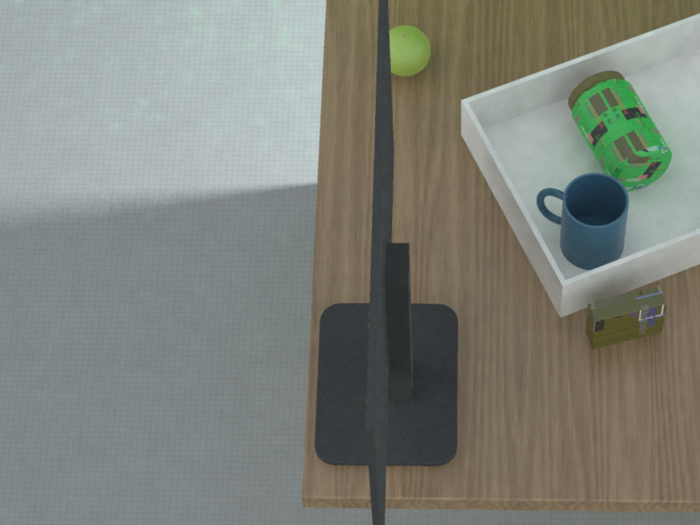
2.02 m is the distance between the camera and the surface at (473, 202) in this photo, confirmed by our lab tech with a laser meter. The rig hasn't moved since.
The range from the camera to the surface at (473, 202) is 2.02 m.
